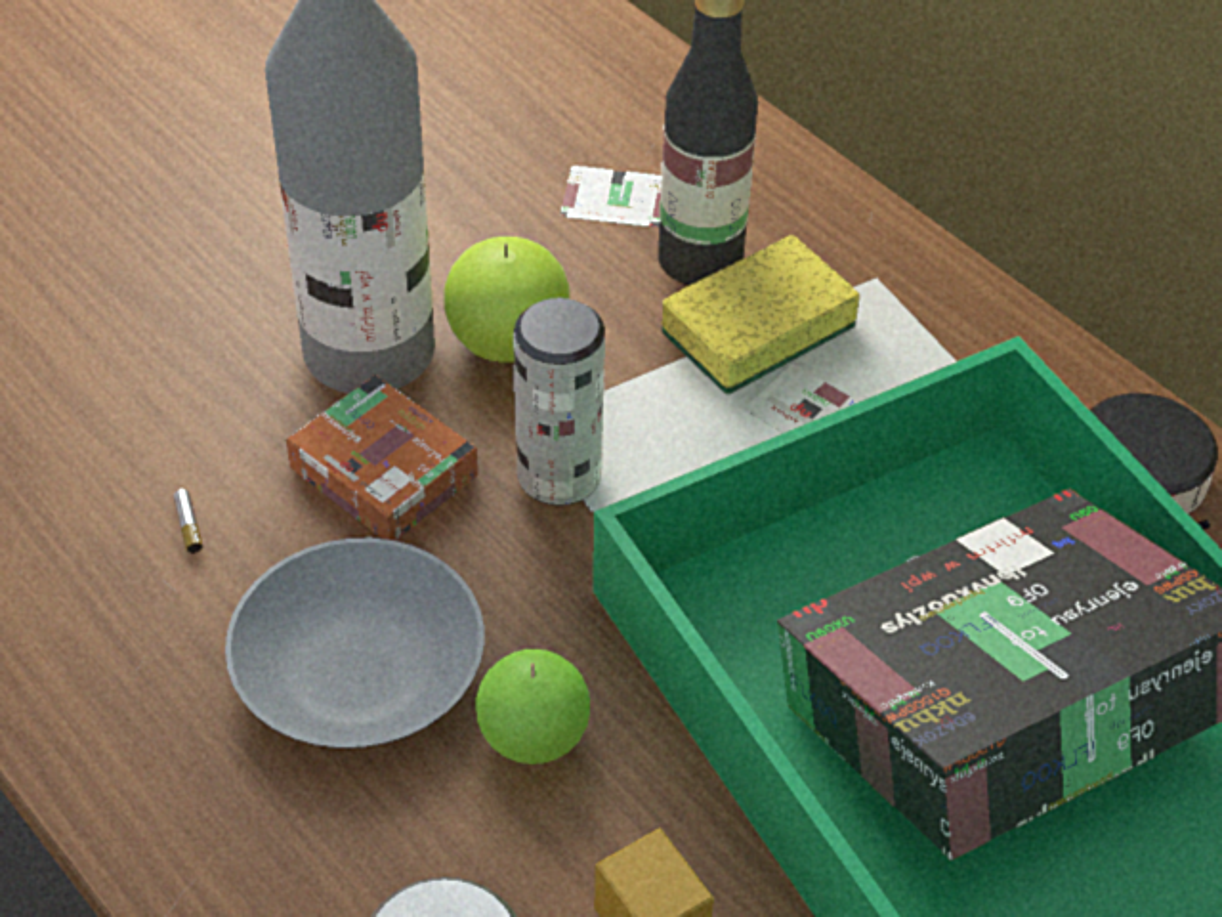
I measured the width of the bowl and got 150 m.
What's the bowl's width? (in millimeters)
It looks closer to 146 mm, so I'd double-check that 150 m.

